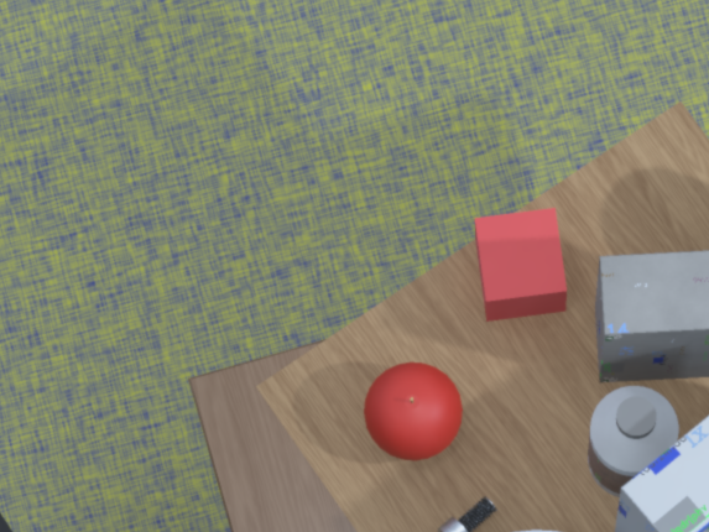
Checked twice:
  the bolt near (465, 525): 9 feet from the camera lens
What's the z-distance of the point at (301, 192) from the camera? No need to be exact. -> 11 feet
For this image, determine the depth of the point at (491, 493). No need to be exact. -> 9 feet
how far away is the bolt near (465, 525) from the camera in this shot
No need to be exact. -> 9 feet
